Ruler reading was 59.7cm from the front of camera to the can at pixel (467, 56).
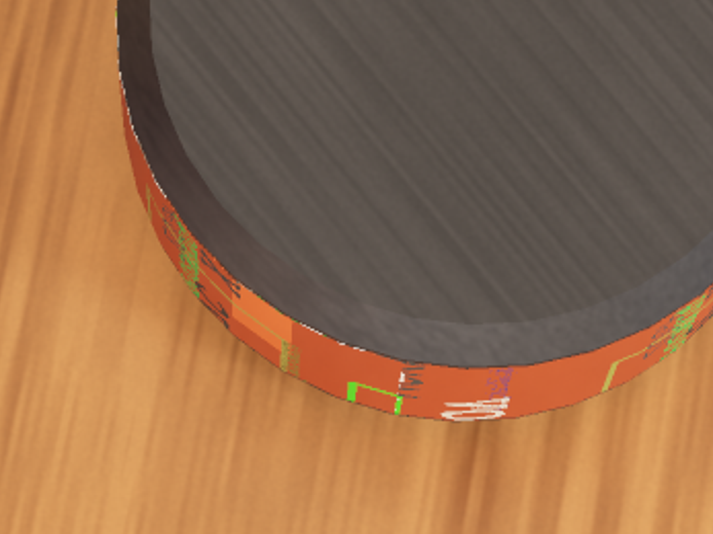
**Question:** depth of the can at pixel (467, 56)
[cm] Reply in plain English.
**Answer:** The camera is 59.7 cm from the can at pixel (467, 56).

